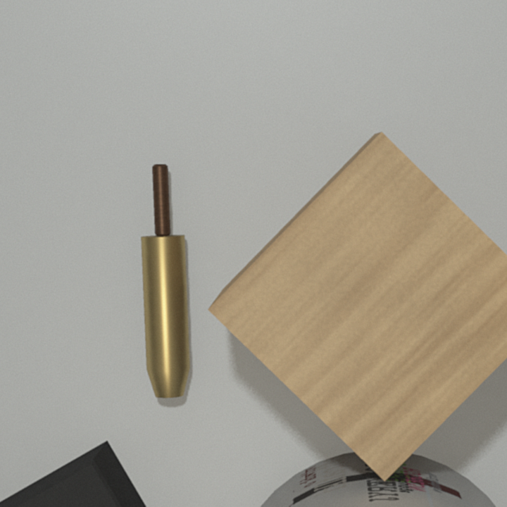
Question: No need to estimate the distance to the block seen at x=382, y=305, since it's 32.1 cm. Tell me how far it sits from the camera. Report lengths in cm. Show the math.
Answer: Distance ≈ 32.1 cm (as stated)
Answer: 32.1 cm
